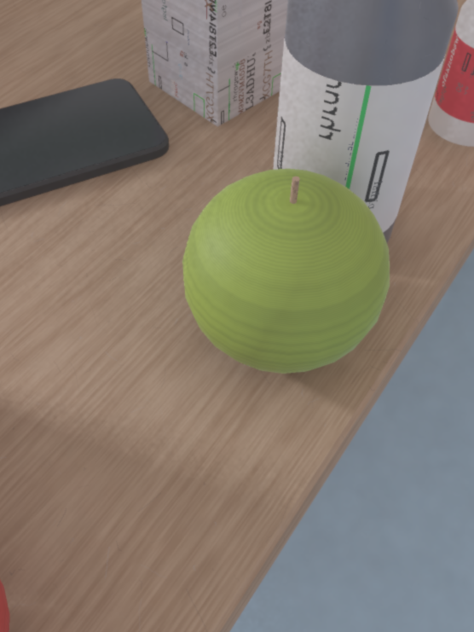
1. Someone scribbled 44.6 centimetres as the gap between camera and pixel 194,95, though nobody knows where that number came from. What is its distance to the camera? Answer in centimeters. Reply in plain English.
The camera is 36.7 cm from pixel 194,95.
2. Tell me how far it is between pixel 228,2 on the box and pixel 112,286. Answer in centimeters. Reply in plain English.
Looks like 15.3 cm.
